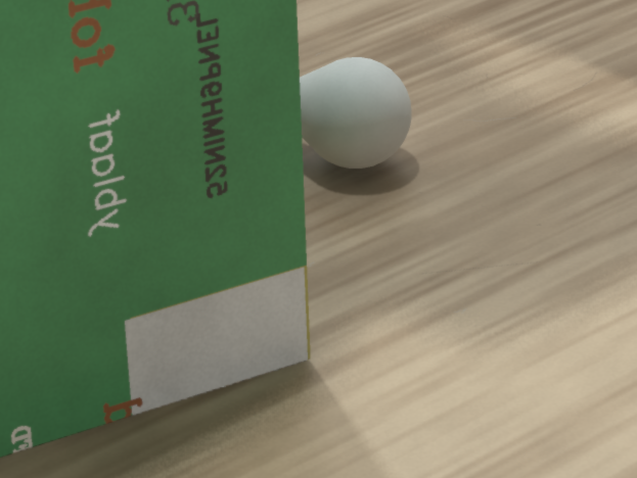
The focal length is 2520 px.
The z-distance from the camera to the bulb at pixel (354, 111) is 0.579 m.
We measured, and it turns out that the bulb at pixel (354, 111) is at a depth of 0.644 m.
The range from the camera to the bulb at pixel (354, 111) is 0.644 m.
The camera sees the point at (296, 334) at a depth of 0.577 m.
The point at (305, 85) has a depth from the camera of 0.655 m.
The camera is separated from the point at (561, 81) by 0.703 m.
